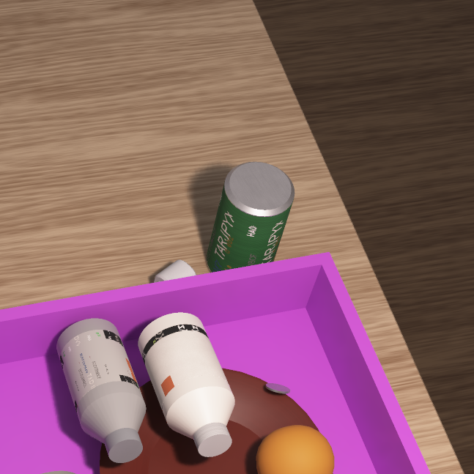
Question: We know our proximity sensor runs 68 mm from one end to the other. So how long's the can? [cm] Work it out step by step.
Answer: Distance ≈ 117.8 cm
Edges: (240, 267), (265, 163)
Apparent size = √((265 - 240)² + (267 - 163)²) = 107 px
Focal length ≈ 1240 px
Physical size = distance × apparent size / focal length = 117.8 × 107 / 1240 = 10.2 cm
